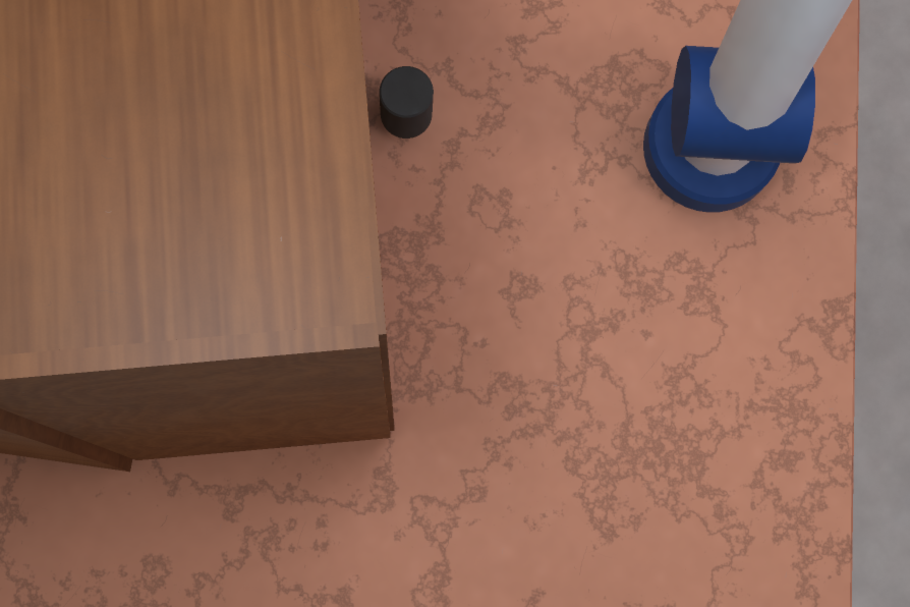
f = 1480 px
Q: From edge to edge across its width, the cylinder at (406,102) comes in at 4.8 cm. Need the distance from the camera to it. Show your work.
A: Real size = 4.8 cm (from the question)
Edge pixels: (380, 102), (432, 102)
Size in pixels = 432 - 380 = 52 px
Depth = focal length * real size / size in pixels = 1480 * 4.8 / 52 = 136.6 cm
